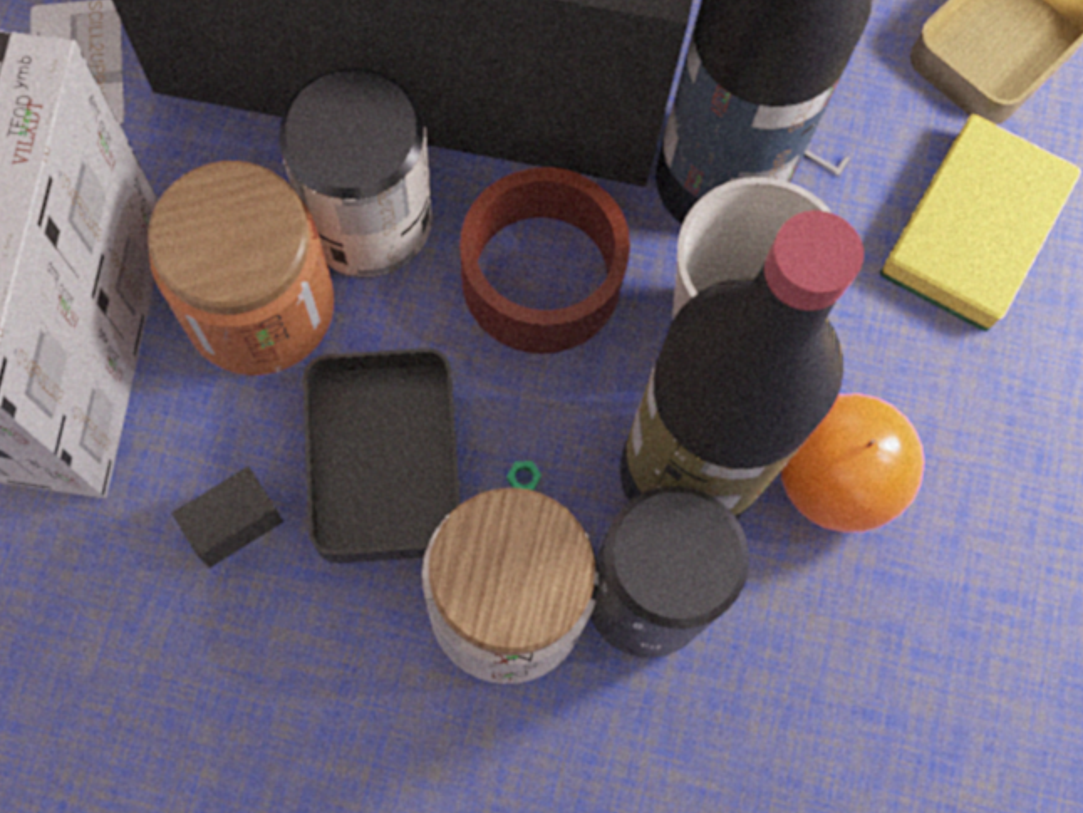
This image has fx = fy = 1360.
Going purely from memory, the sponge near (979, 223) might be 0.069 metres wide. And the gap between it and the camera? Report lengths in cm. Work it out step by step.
True span: about 7.0 cm
Edges: (925, 193), (1037, 253)
Span in the image = sqrt((1037 - 925)^2 + (253 - 193)^2) = 127 px
Distance = focal length * true span / span in the image = 1360 * 7.0 / 127 = 75.0 cm
